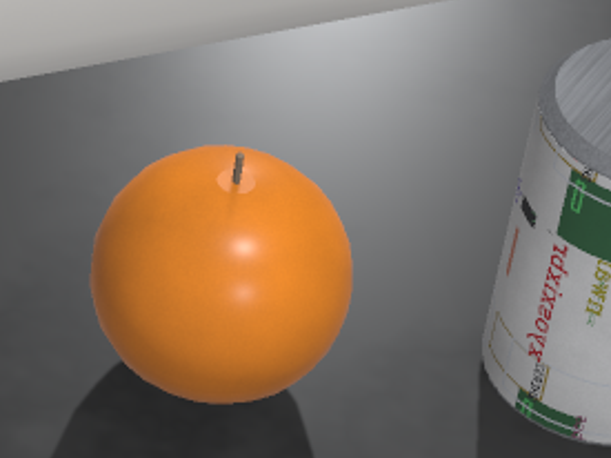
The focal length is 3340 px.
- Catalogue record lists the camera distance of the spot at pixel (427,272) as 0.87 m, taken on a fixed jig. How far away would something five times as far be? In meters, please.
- 4.35 m
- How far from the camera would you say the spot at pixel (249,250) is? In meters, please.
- 0.783 m
